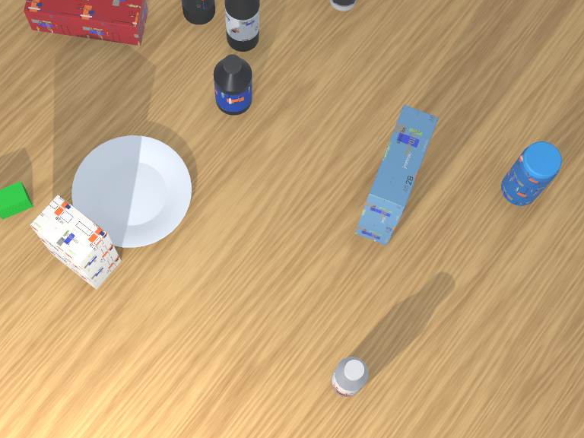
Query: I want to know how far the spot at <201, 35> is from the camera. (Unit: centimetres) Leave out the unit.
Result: 174
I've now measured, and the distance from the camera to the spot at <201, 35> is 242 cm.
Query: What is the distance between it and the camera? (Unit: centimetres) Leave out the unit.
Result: 242
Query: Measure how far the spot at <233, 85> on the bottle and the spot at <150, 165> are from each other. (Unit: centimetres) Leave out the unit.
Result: 29
